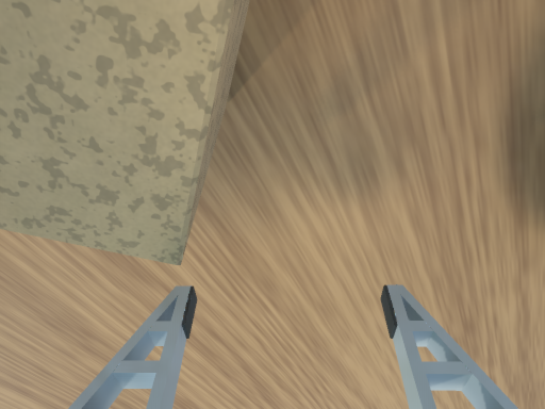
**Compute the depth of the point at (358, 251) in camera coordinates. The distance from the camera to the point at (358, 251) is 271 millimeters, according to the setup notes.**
271 millimeters

